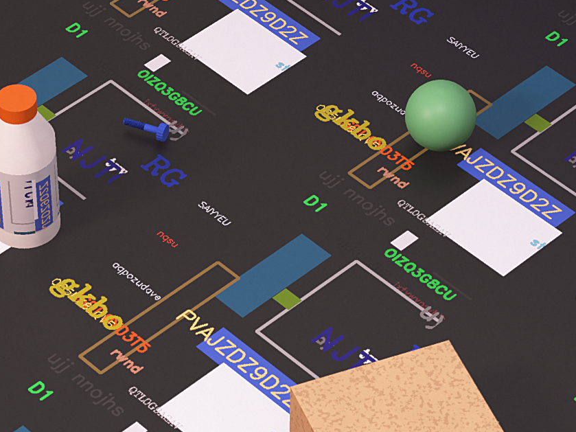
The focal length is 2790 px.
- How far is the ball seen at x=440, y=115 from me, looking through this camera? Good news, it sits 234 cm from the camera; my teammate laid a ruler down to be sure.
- 234 cm
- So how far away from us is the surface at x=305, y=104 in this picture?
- 242 cm
